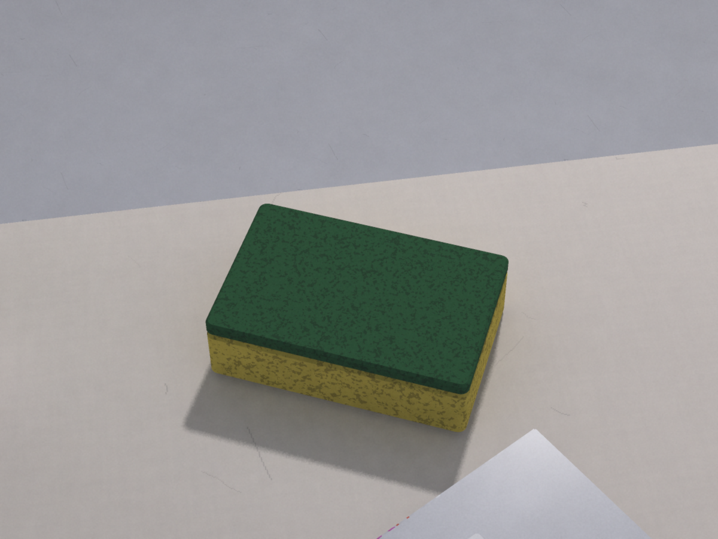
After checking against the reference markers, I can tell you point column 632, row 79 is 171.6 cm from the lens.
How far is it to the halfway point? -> 85.8 cm.
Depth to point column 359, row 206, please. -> 67.6 cm.
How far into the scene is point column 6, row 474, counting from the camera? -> 58.7 cm.
